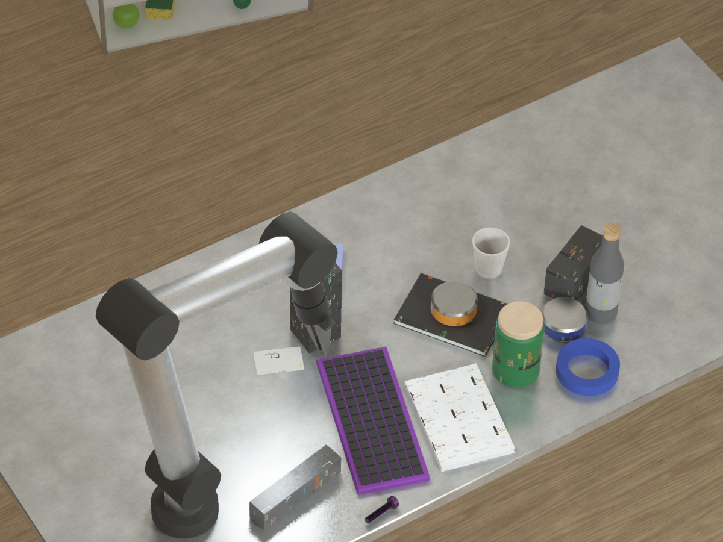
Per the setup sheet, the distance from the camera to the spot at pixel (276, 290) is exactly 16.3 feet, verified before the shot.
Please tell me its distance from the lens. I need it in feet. 16.3 feet from the camera.
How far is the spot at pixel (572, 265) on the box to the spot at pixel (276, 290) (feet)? Straight line: 1.8 feet.
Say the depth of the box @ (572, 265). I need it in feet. 16.1 feet from the camera.
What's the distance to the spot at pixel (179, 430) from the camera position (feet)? Depth: 14.4 feet.
